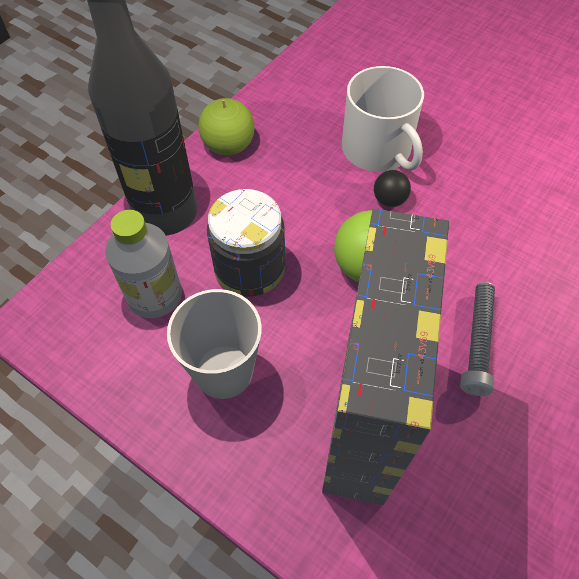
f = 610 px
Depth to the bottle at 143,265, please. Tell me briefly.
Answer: It's about 22.4 inches away.
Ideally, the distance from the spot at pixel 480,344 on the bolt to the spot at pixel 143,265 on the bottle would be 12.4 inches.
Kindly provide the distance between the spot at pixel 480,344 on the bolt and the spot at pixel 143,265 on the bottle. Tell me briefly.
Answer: roughly 13.3 inches
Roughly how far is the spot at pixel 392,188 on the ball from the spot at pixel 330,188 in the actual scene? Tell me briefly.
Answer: Looks like 3.2 inches.
